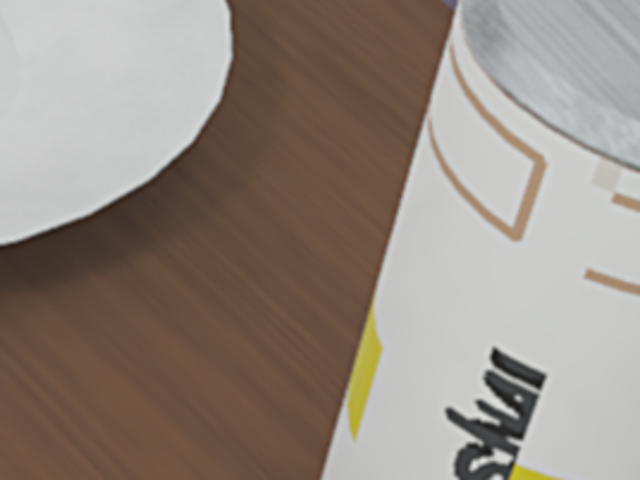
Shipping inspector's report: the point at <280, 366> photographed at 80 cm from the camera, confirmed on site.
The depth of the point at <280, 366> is 80 cm.
